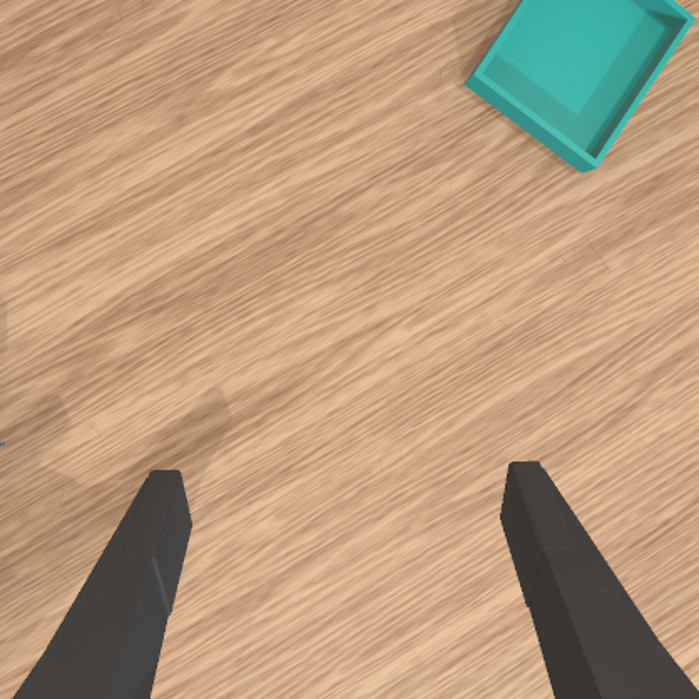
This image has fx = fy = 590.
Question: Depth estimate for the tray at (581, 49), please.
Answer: 30.5 cm

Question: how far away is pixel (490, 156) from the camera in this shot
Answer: 30.8 cm

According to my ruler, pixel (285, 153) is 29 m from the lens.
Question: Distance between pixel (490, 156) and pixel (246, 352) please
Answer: 16.3 cm

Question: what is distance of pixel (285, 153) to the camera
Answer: I think there's been a mix-up: it looks like 29.2 cm, not 29 m.

